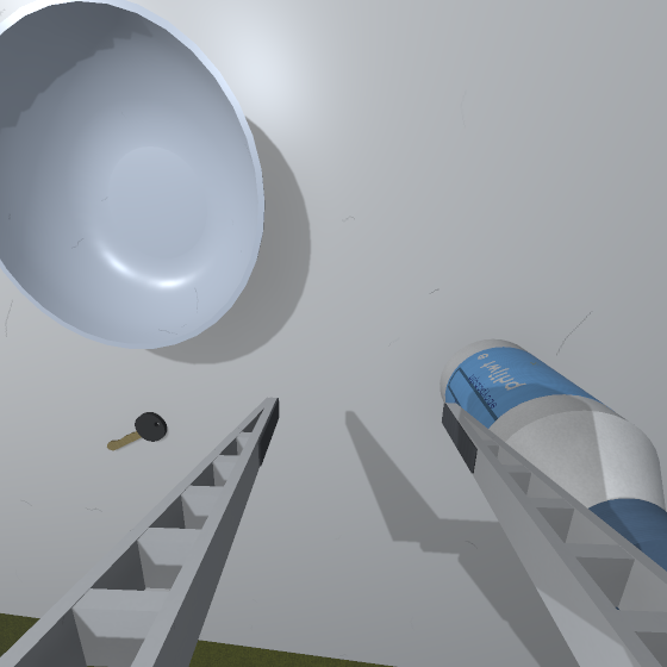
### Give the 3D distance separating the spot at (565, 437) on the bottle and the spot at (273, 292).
15.8 cm

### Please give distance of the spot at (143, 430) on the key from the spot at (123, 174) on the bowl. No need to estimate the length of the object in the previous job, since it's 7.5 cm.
17.3 cm

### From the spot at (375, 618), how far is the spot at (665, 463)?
24.6 cm

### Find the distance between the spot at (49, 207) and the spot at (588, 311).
31.4 cm

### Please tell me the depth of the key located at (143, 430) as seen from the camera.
23.2 cm

